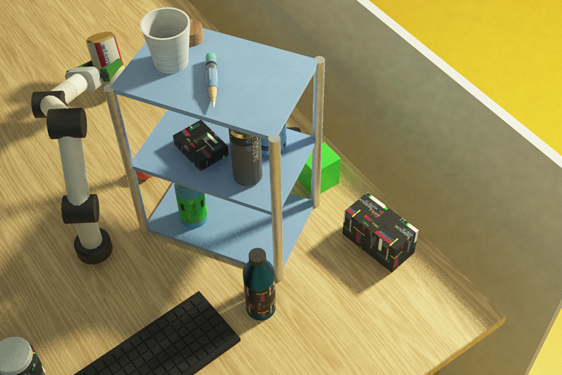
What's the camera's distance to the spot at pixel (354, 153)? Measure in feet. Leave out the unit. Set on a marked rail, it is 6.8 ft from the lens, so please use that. 6.8
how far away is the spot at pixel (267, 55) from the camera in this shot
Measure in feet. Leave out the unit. 4.5
